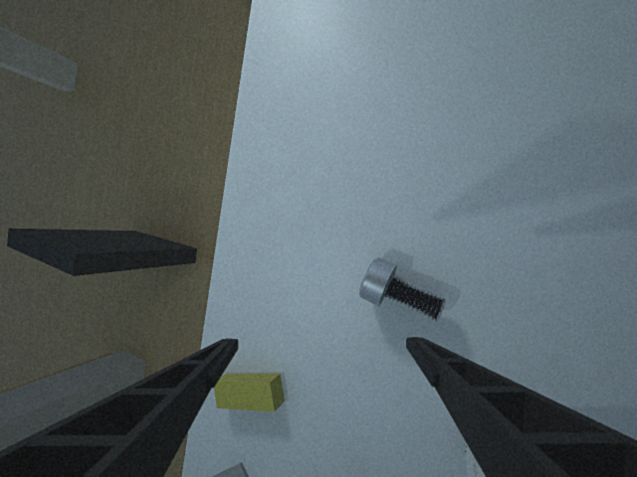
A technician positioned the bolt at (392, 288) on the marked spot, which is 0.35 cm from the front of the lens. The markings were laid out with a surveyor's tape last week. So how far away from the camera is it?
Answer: It looks closer to 22.1 cm, so I'd double-check that 0.35 cm.
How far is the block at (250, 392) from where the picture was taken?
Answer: 28.8 cm.
